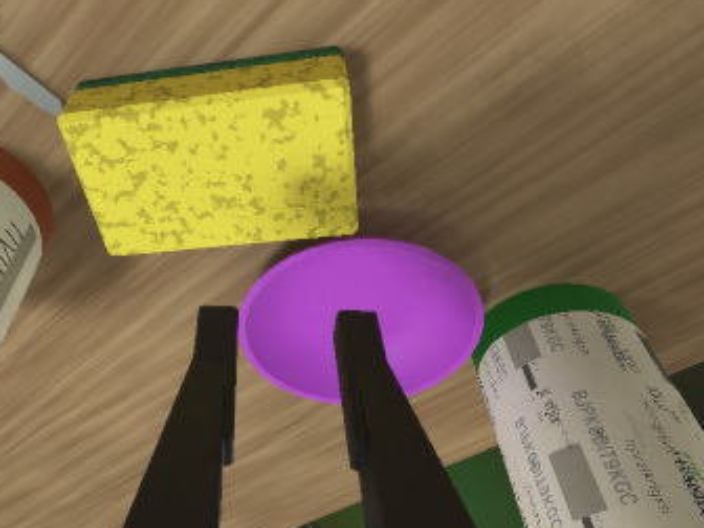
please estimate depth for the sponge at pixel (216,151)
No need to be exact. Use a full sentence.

The range from the camera to the sponge at pixel (216,151) is 7 in.

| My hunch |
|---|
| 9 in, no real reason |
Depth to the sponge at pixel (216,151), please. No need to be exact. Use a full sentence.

The sponge at pixel (216,151) is at a depth of 7 in.

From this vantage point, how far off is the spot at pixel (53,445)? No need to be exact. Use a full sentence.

The z-distance from the camera to the spot at pixel (53,445) is 12 in.

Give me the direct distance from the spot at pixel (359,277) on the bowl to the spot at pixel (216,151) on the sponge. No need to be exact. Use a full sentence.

The distance from the spot at pixel (359,277) on the bowl to the spot at pixel (216,151) on the sponge is 4 in.

